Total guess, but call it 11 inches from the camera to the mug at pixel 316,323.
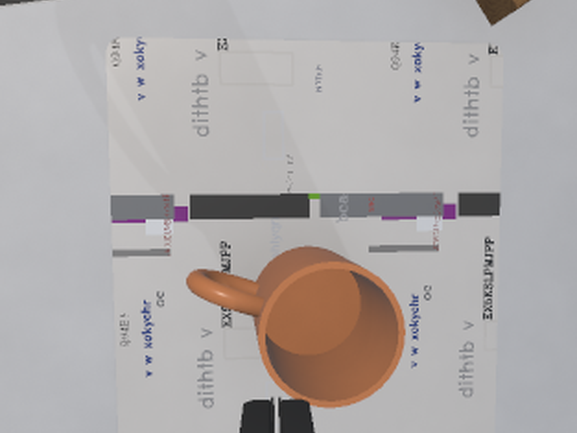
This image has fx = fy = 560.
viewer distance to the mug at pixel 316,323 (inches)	13
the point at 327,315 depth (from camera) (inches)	13
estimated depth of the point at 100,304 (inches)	12
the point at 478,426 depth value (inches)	13
